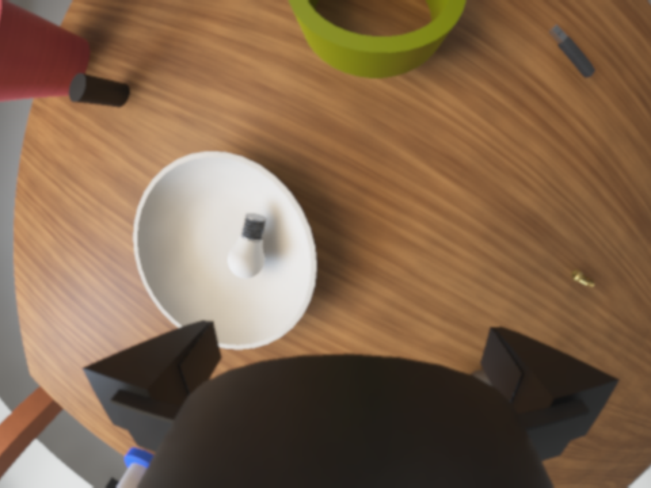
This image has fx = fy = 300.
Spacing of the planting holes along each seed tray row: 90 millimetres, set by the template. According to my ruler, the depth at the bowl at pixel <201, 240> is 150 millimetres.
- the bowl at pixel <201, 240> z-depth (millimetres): 150
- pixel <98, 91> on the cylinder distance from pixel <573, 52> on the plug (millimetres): 245
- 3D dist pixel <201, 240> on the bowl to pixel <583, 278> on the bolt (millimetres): 216
